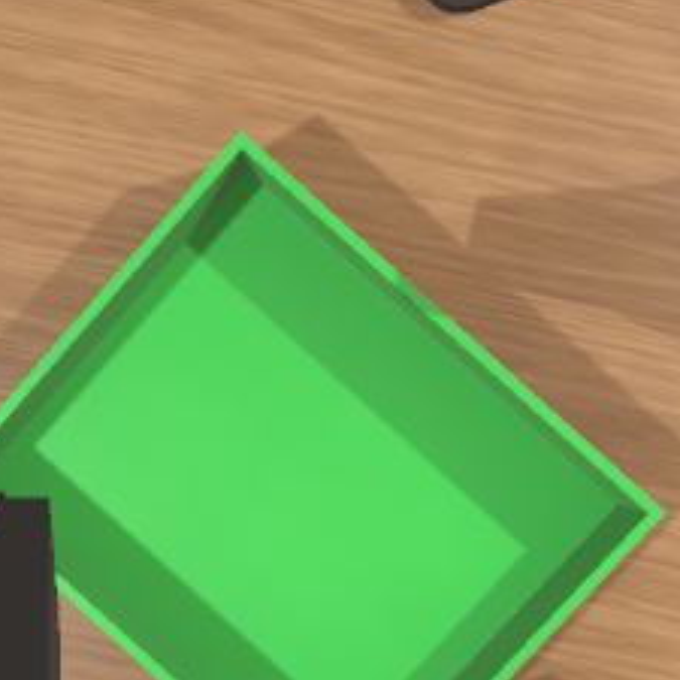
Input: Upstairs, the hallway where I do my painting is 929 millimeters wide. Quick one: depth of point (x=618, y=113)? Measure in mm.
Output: 280 millimeters
